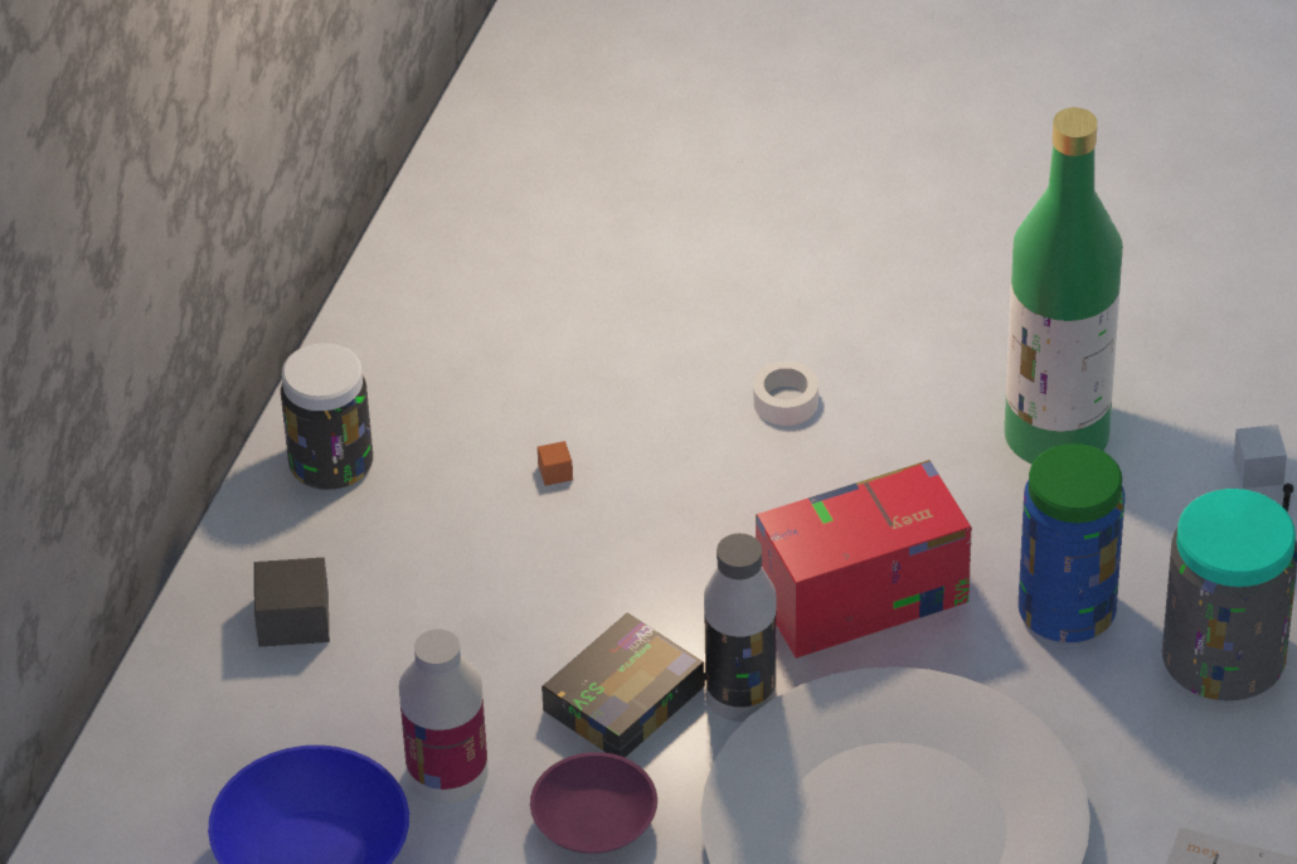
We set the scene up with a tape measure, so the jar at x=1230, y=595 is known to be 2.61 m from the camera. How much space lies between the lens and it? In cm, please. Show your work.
Depth = 261.0 cm (as stated)
Answer: 261.0 cm
